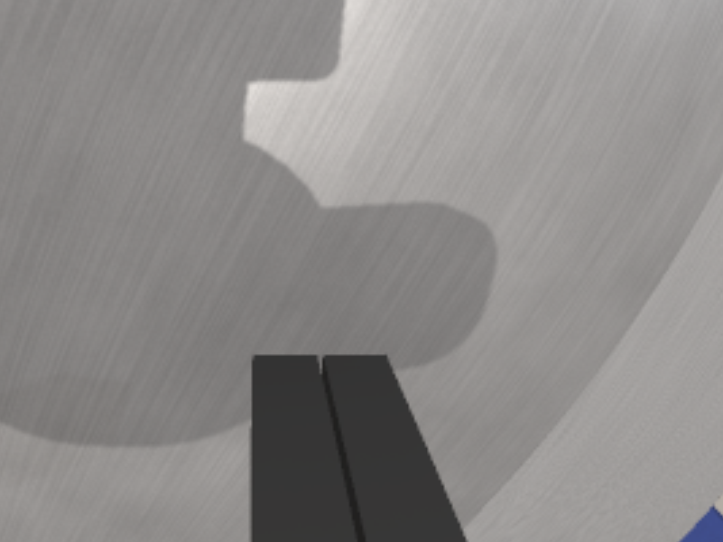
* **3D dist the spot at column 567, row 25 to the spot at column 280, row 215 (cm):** 7.4
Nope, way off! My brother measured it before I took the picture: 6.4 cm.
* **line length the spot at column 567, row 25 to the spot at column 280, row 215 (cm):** 6.4
